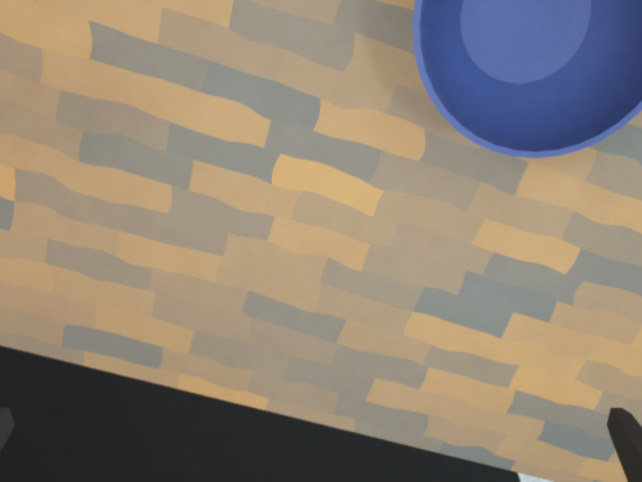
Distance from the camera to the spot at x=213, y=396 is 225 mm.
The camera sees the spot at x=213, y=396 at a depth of 225 mm.
